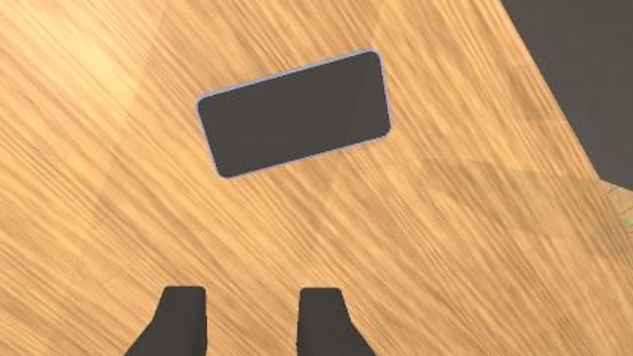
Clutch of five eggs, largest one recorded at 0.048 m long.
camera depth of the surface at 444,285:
0.405 m
